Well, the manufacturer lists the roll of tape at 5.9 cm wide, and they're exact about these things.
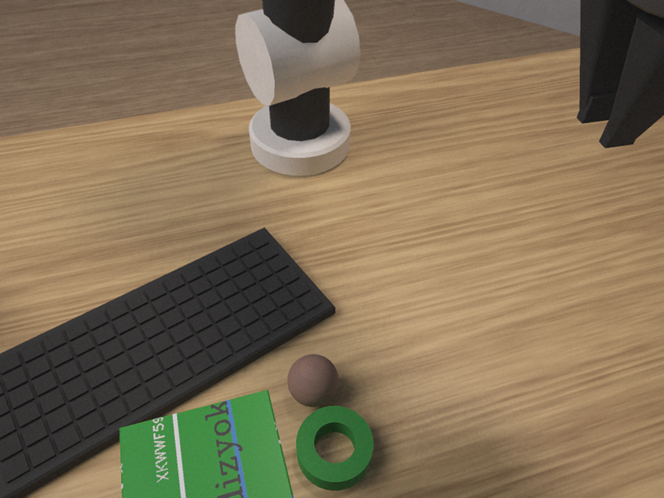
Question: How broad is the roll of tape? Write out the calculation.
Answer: Real span: about 5.9 cm, as given
There's nothing to calculate: the width is 5.9 cm.
